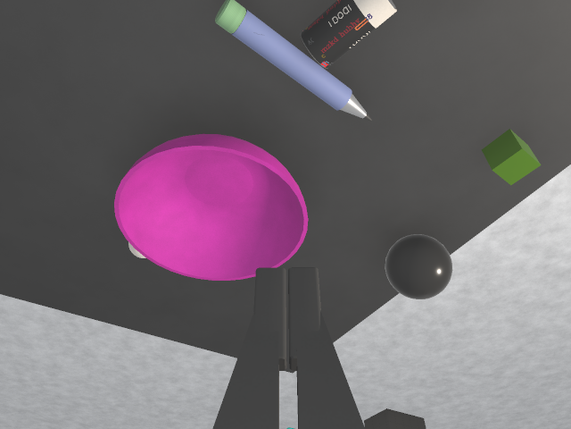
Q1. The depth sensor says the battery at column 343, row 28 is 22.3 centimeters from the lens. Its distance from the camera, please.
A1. 22.3 centimeters

